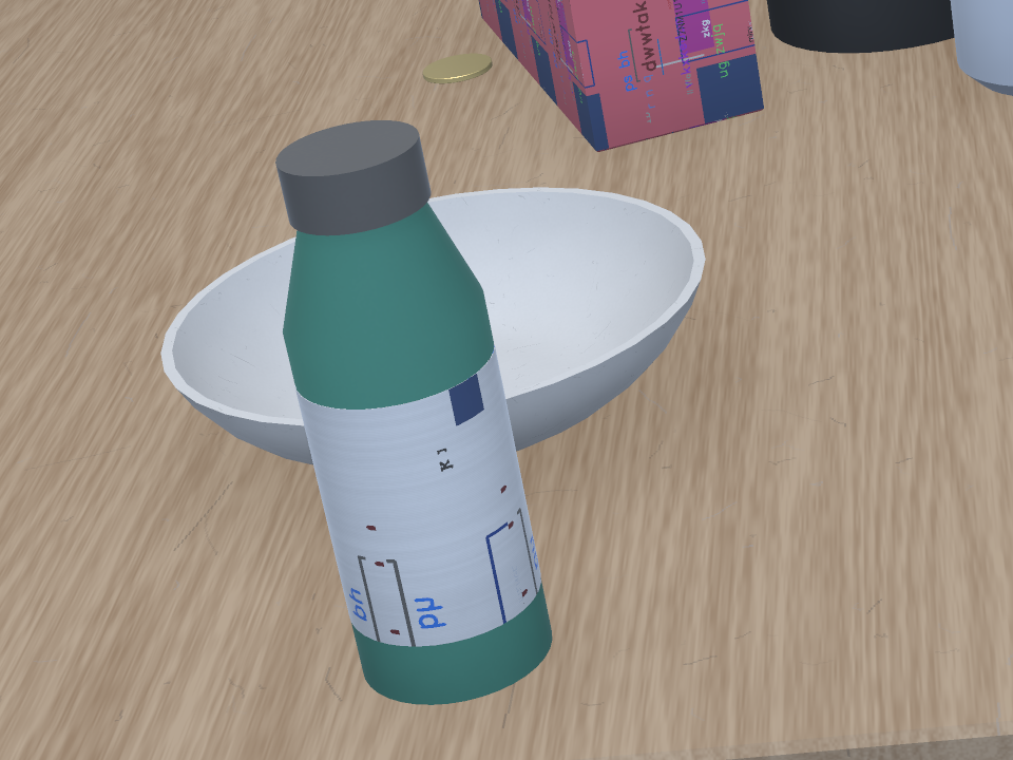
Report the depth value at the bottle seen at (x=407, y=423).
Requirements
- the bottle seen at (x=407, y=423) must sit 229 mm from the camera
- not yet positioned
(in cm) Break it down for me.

Physical size ≈ 4.3 cm
Opposite edges: (306, 434), (504, 390)
Size in pixels = √((504 − 306)² + (434 − 390)²) = 203 px
Focal length ≈ 2680 px
Depth = focal length × physical size / size in pixels = 2680 × 4.3 / 203 = 56.8 cm
